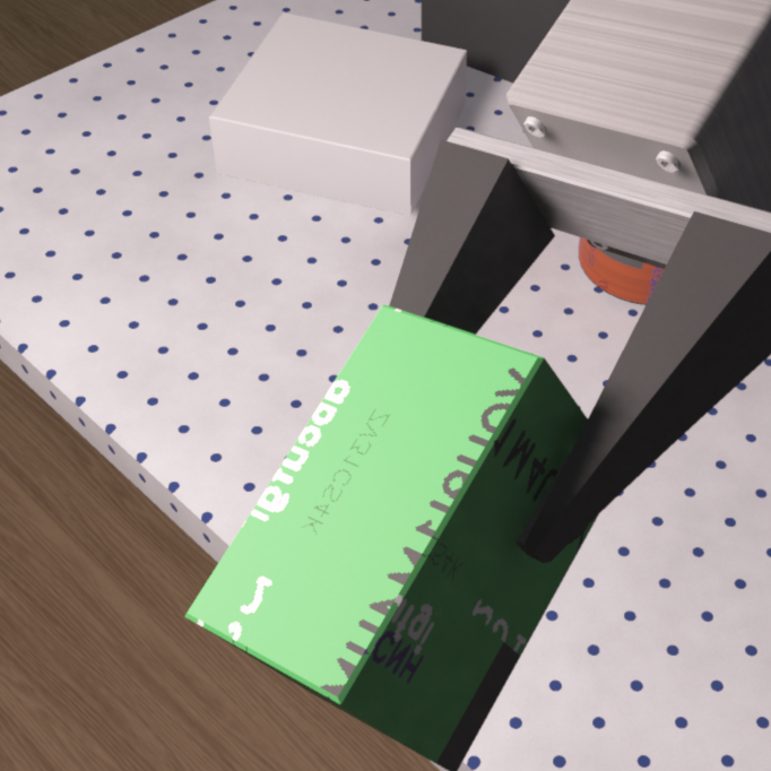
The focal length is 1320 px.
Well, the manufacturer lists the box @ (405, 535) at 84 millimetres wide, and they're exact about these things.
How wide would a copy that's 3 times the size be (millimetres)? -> 252
